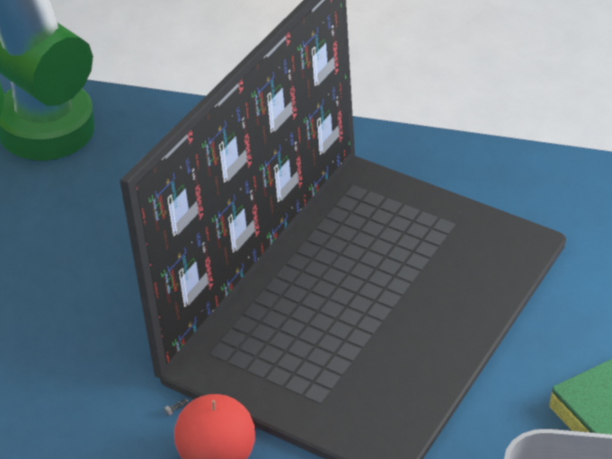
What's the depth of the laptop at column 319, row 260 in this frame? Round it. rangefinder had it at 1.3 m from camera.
1.3 m.
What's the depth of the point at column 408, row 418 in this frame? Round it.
1.2 m.
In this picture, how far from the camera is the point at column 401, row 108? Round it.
2.4 m.
